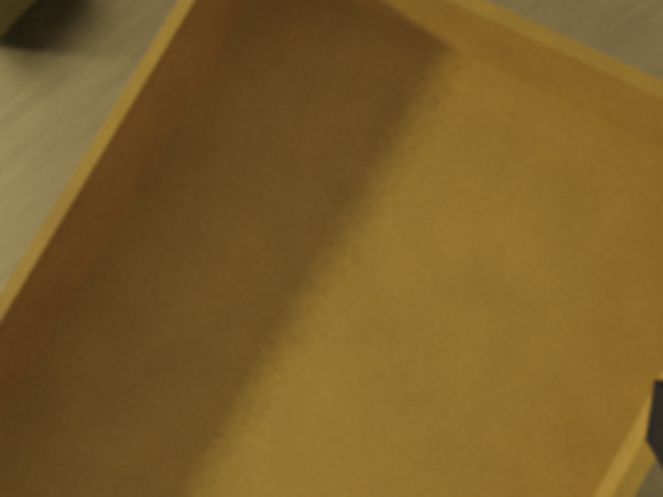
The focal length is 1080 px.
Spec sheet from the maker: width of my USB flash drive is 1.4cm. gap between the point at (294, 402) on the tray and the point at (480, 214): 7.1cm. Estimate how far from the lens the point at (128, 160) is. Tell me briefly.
The z-distance from the camera to the point at (128, 160) is 29.3cm.
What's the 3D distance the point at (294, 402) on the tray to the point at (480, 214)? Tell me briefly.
From the point at (294, 402) on the tray to the point at (480, 214) it is 7.1cm.
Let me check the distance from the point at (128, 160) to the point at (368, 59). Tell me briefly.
Straight-line distance, the point at (128, 160) to the point at (368, 59): 7.3cm.
